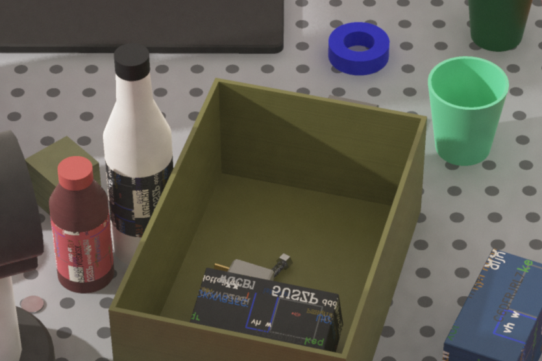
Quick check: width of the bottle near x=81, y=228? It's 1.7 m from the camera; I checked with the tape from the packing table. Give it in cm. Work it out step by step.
Depth ≈ 170.0 cm, as given
Edges: (52, 227), (110, 221)
Size in the image = √((110 − 52)² + (227 − 221)²) = 58 px
Focal length ≈ 1960 px
Actual size = depth × size in the image ÷ focal length = 170.0 × 58 ÷ 1960 = 5.0 cm
